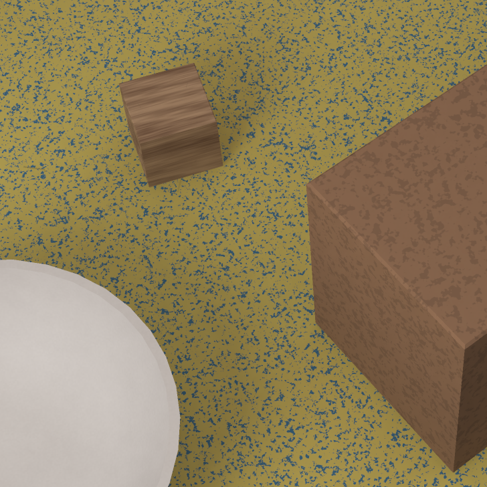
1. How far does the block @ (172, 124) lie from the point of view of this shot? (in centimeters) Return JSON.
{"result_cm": 53.9}
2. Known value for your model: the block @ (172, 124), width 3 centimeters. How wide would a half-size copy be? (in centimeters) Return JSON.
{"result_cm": 1.5}
